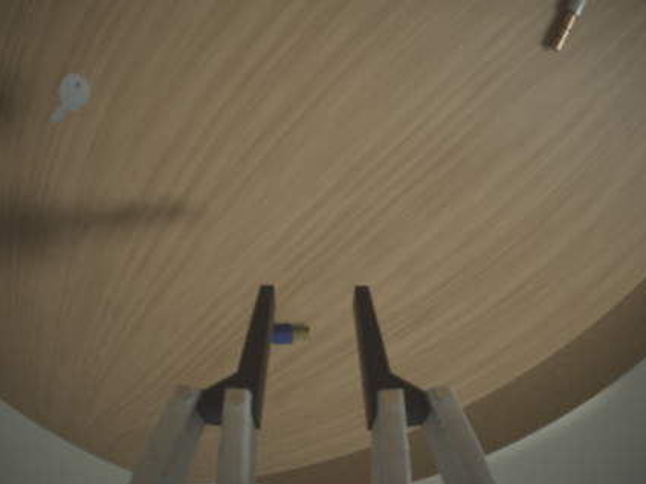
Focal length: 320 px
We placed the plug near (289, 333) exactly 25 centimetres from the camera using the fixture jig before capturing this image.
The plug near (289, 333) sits 25 centimetres from the camera.
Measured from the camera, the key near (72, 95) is 14.3 centimetres away.
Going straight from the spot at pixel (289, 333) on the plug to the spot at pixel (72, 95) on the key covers 23.5 centimetres.
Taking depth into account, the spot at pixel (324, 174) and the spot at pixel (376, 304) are 11.7 centimetres apart.
